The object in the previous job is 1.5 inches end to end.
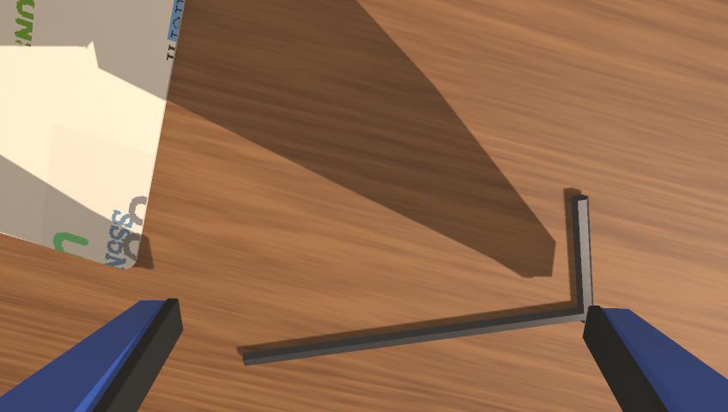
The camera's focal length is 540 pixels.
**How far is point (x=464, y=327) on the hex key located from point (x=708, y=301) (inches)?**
2.1 inches

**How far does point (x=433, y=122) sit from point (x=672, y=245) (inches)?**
2.3 inches

